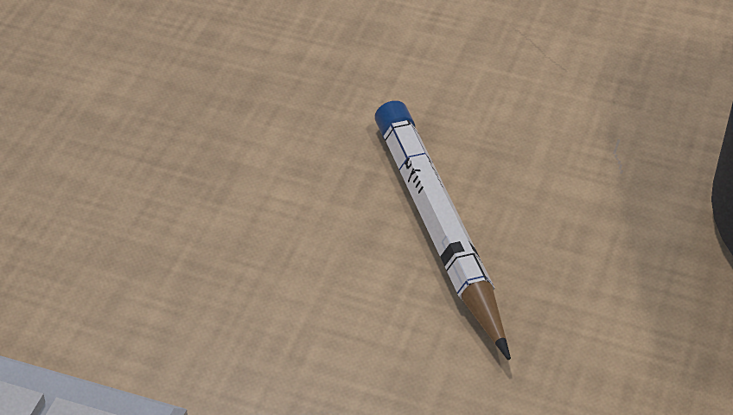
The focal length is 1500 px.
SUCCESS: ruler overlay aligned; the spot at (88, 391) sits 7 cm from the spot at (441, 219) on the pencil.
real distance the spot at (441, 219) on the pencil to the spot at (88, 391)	7 cm.
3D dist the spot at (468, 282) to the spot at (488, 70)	6 cm.
